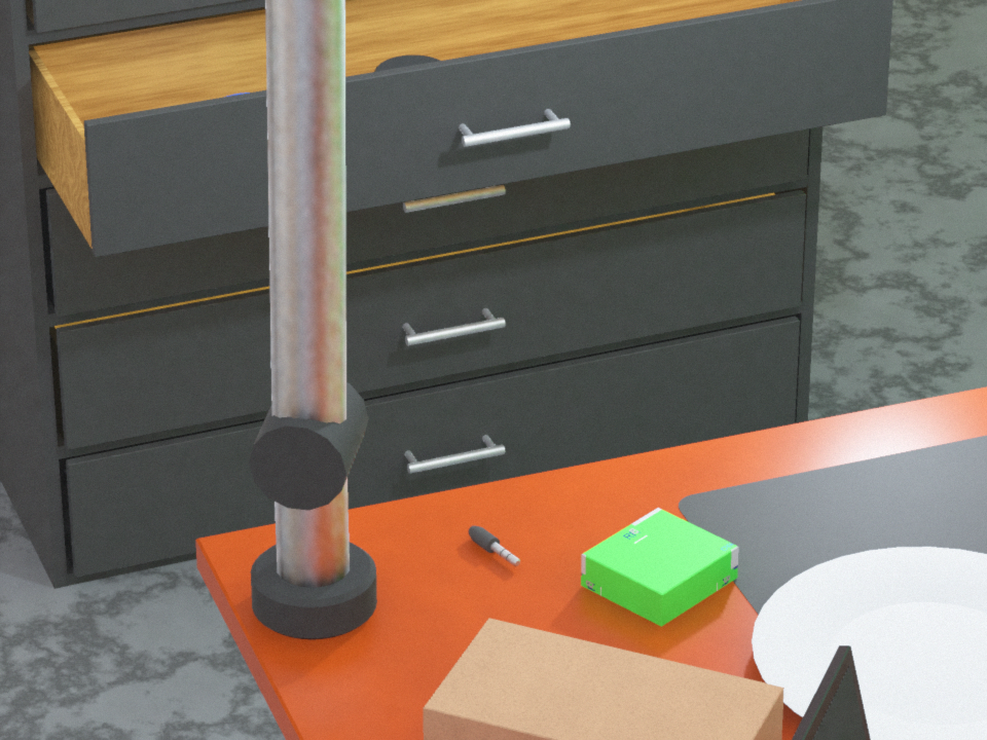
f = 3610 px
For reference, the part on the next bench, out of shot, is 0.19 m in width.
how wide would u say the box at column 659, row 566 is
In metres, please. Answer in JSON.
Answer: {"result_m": 0.09}
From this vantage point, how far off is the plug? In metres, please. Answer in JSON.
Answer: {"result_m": 2.7}
